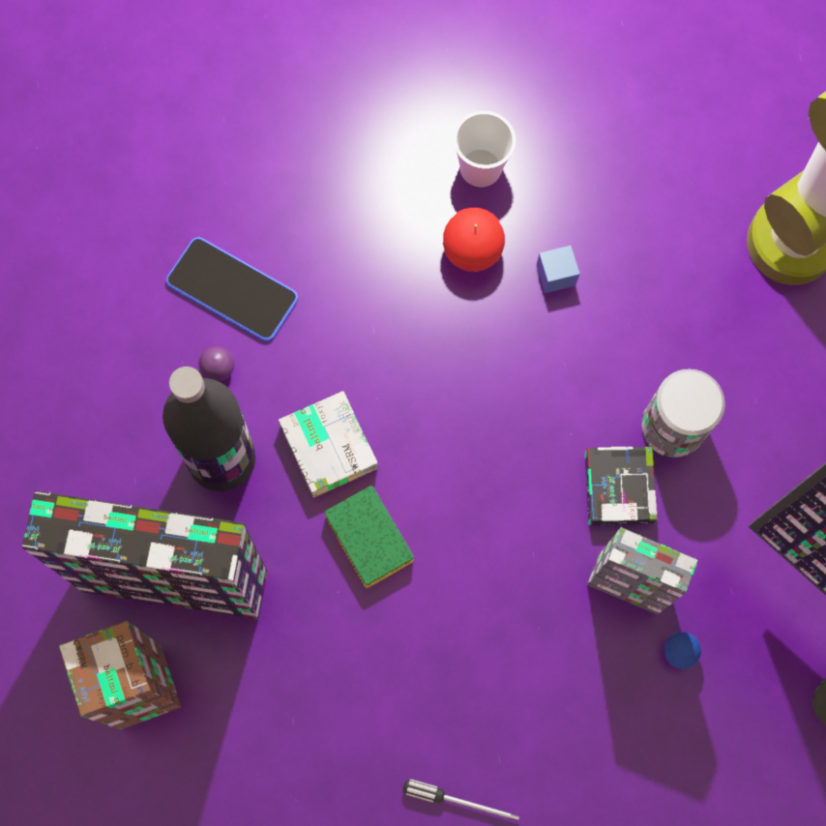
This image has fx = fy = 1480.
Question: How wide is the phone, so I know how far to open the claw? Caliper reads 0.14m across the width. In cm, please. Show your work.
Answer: True span ≈ 14.0 cm (from the question)
Answer: 14.0 cm
